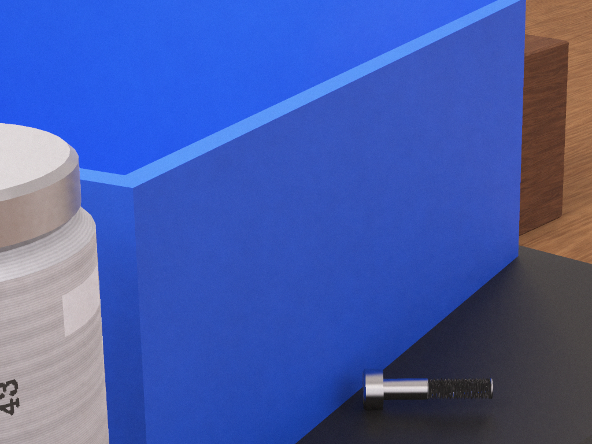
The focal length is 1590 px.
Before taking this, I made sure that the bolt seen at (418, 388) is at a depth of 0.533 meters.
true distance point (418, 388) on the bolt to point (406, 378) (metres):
0.006
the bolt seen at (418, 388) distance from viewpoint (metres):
0.533
